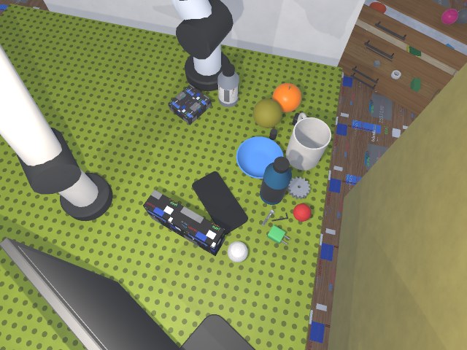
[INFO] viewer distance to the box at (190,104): 83 cm
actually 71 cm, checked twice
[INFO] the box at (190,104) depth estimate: 71 cm
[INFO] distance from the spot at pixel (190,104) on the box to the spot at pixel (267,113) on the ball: 17 cm
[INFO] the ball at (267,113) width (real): 6 cm
